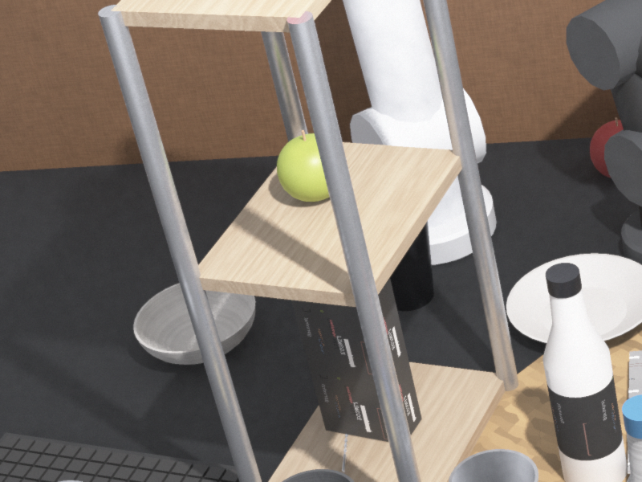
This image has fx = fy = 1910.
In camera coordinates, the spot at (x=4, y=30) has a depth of 2.37 m.
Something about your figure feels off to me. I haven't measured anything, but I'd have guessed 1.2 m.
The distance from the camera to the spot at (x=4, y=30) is 2.37 m.
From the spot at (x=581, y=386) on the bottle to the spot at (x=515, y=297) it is 0.32 m.
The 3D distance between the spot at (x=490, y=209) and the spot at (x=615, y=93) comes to 0.25 m.
